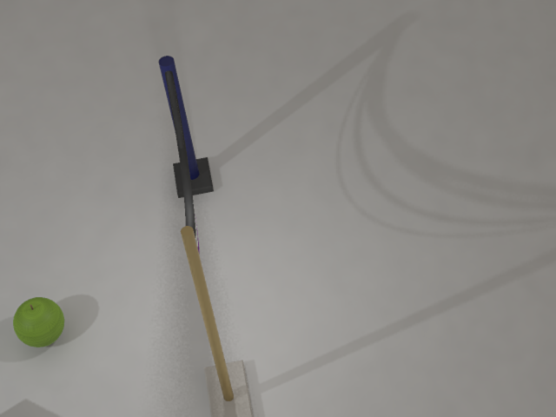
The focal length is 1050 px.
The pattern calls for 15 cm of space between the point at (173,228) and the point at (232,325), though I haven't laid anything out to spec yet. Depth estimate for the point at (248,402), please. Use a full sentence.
The distance between the lens and the point at (248,402) is 146 cm.
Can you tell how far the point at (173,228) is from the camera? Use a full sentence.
The camera depth at the point at (173,228) is 168 cm.
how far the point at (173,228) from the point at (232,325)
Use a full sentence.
The vector from the point at (173,228) to the point at (232,325) has a length of 21 cm.
